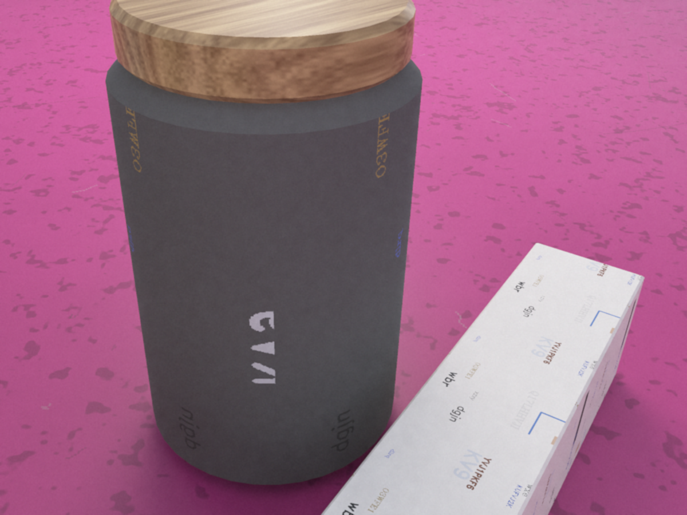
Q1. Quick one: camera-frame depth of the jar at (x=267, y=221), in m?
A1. 0.18 m

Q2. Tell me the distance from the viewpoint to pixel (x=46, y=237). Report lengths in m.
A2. 0.356 m

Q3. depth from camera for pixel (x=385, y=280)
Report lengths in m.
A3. 0.211 m

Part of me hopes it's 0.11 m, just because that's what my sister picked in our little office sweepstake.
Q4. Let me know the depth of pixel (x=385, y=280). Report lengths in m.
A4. 0.211 m

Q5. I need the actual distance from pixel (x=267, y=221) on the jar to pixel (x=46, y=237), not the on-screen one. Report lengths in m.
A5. 0.213 m

